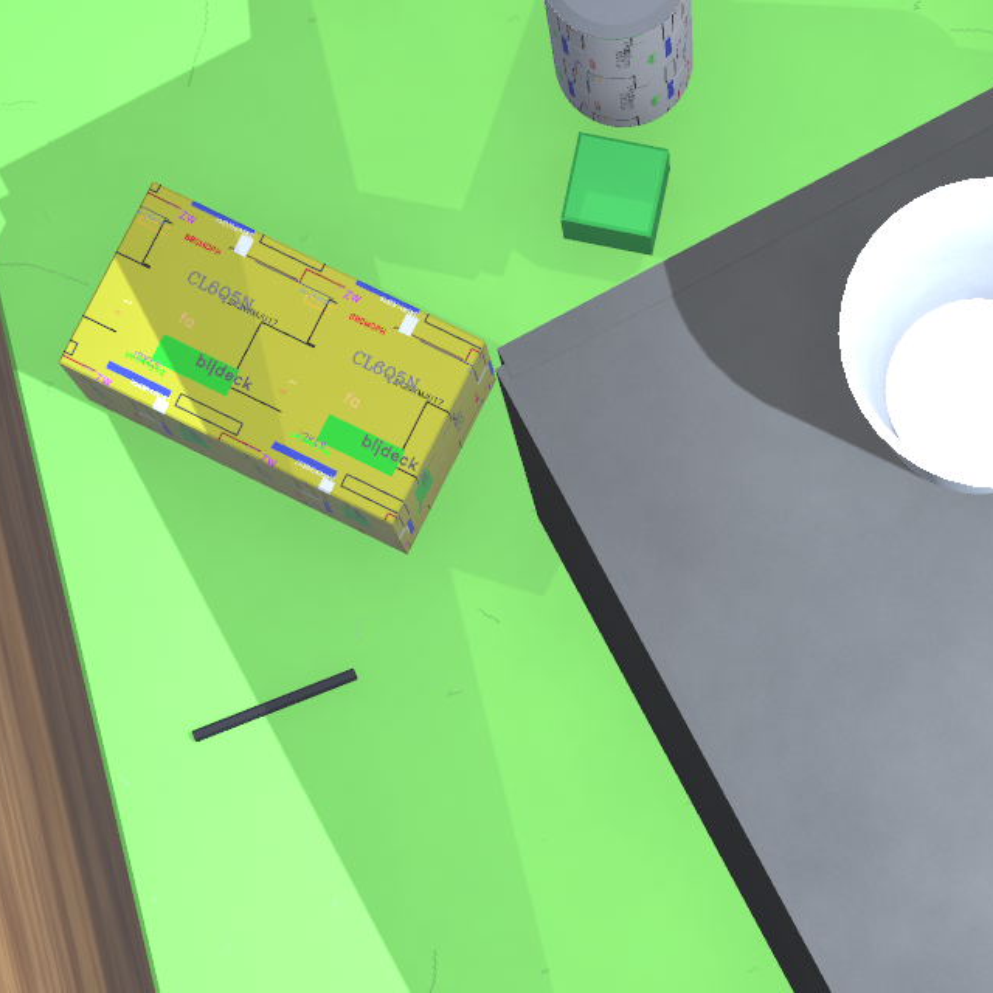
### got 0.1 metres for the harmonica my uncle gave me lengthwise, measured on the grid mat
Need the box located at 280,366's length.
Estimated 0.15 metres.

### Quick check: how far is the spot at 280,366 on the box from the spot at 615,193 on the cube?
My estimate is 0.15 metres.

